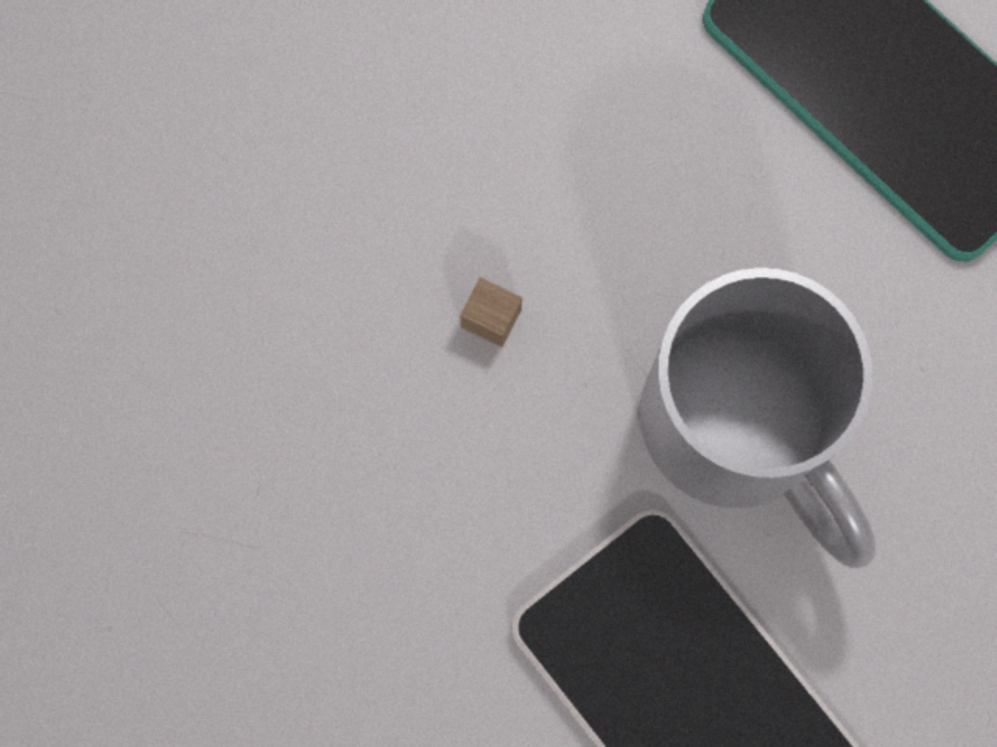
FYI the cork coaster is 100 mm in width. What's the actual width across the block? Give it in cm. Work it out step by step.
Distance from the camera ~ 62.8 cm
Endpoints: (467, 300), (513, 323)
Apparent size = sqrt((513 - 467)**2 + (323 - 300)**2) = 51 px
Focal length ~ 1690 px
Actual size = distance from the camera * apparent size / focal length = 62.8 * 51 / 1690 = 1.9 cm
